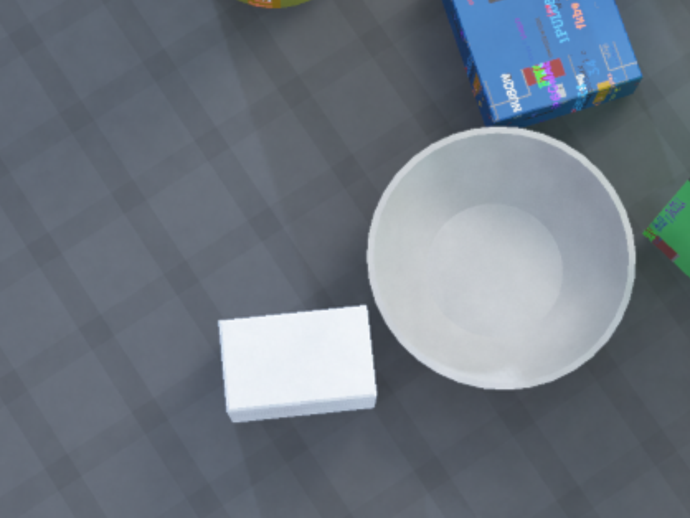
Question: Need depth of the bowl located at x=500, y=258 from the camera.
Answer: It's about 805 mm away.

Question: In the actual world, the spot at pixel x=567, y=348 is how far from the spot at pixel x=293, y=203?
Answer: About 149 mm apart.

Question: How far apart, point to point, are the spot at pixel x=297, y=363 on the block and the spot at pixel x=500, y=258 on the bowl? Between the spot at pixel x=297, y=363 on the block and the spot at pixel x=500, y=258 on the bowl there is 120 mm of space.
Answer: I get 120 mm.

